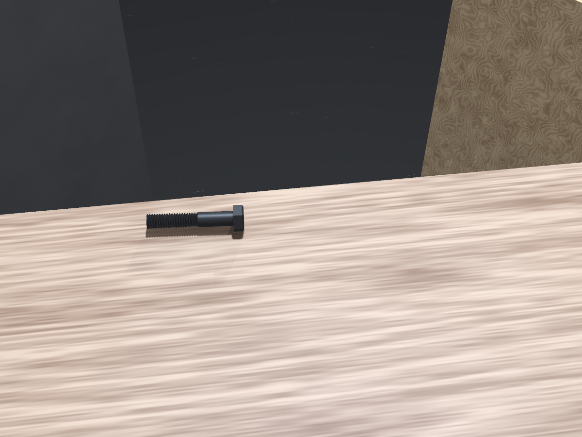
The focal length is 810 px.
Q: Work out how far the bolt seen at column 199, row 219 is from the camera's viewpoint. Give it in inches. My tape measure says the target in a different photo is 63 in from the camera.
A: 10.2 in.
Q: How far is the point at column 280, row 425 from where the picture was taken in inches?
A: 8.6 in.
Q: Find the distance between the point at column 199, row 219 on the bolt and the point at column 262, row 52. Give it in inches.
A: 90.7 in.
